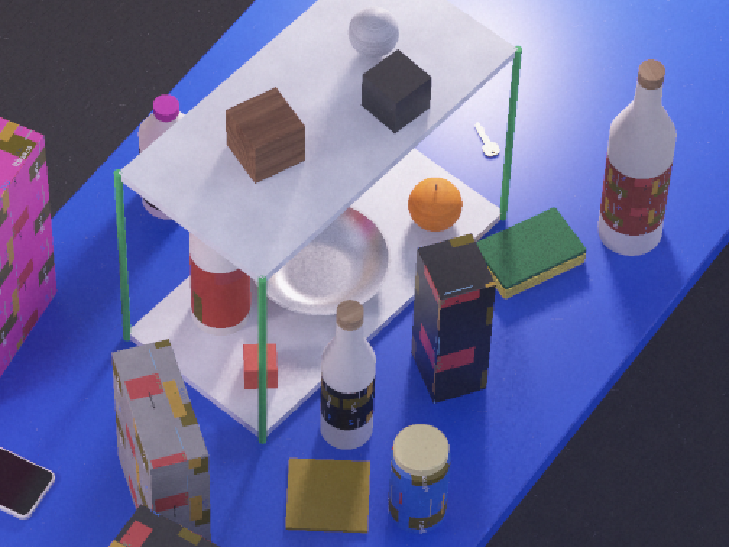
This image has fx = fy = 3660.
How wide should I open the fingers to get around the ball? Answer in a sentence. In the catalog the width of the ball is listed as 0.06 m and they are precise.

It's 0.06 m.

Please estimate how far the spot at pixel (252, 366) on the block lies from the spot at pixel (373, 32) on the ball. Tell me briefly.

Straight line: 0.46 m.

